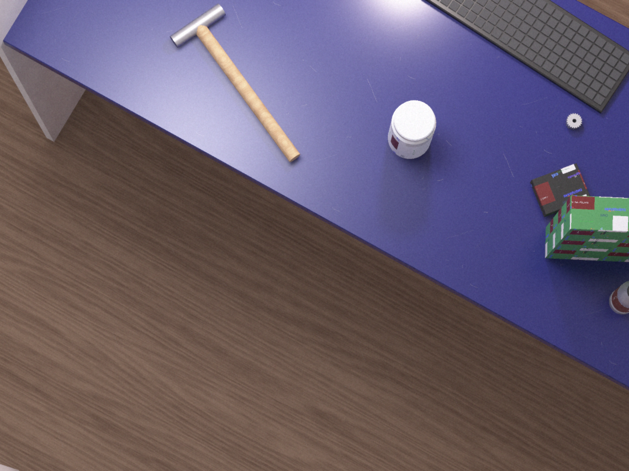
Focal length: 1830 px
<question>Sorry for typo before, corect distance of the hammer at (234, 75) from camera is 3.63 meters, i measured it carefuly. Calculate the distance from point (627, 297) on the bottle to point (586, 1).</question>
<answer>approx. 1.34 meters</answer>
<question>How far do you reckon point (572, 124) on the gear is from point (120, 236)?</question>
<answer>approx. 1.32 meters</answer>
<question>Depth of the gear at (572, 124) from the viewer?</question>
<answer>approx. 3.63 meters</answer>
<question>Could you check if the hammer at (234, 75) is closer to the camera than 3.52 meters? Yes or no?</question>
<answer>no</answer>
